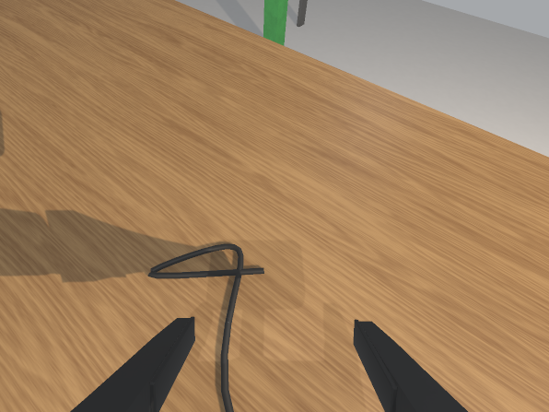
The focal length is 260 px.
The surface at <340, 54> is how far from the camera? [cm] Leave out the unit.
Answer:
237.1
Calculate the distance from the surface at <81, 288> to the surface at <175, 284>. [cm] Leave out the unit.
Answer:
6.2
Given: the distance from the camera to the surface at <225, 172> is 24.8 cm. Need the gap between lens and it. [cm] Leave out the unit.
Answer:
24.8
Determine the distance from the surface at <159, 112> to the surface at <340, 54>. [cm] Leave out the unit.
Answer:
253.9
